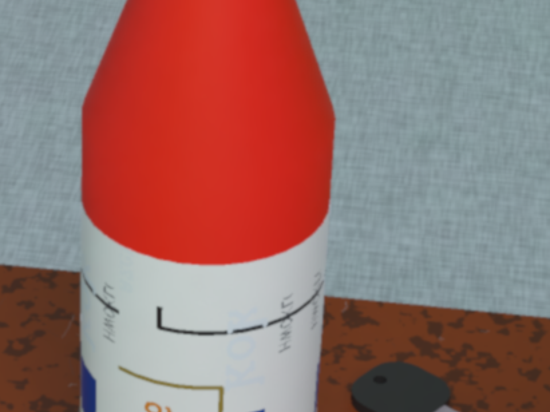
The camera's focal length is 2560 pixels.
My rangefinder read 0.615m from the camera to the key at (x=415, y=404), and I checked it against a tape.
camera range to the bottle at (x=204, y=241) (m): 0.493
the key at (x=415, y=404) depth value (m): 0.615
